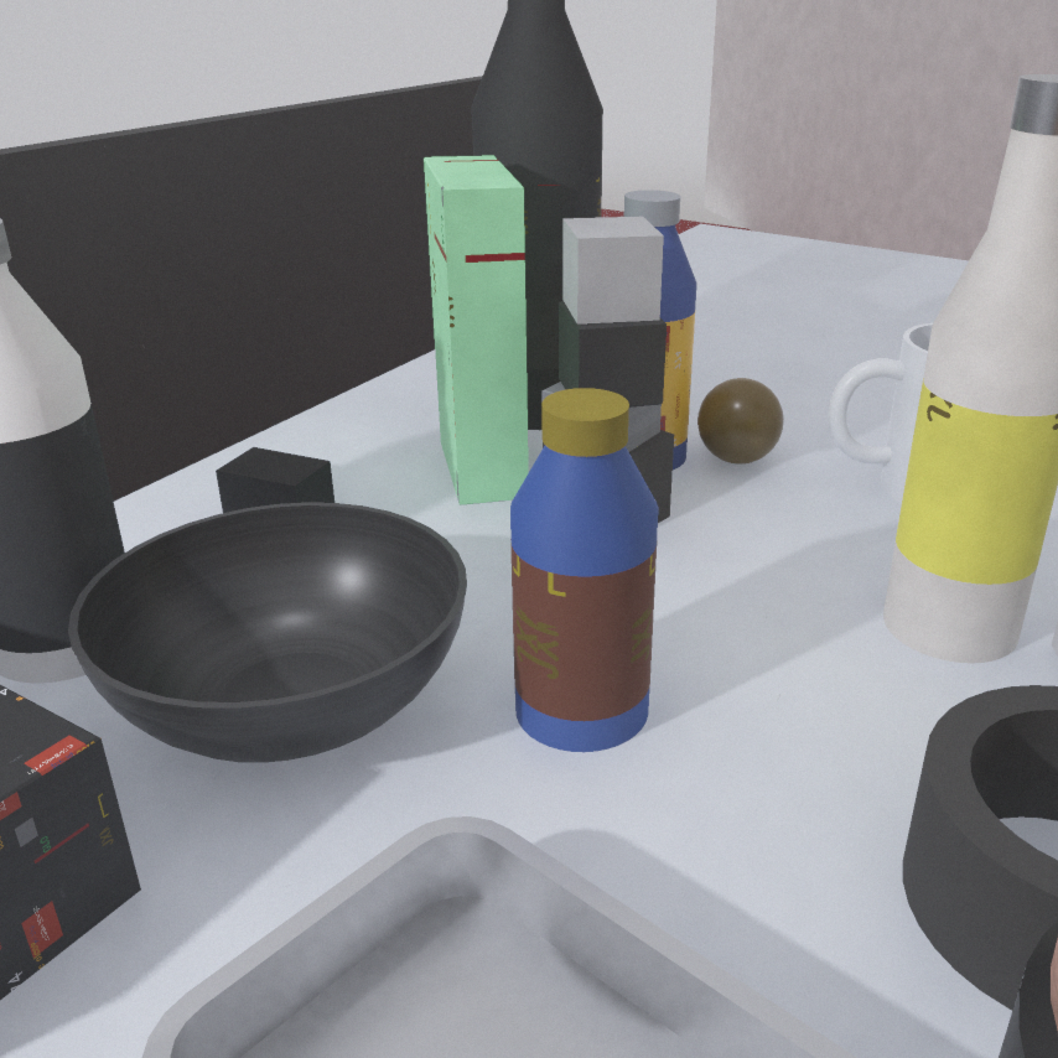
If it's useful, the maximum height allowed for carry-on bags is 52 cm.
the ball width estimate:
5 cm
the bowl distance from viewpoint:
46 cm
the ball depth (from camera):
60 cm
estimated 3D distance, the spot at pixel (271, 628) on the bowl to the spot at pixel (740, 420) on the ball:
28 cm
